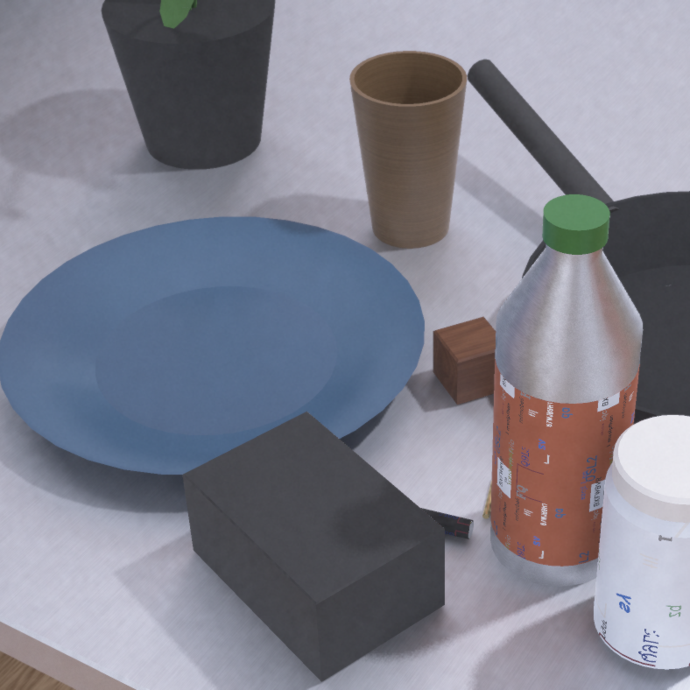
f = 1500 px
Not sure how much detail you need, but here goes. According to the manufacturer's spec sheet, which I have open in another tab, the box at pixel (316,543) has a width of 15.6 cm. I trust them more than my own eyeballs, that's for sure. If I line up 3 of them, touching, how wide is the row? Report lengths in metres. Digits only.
0.468
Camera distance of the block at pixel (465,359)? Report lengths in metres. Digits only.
1.06
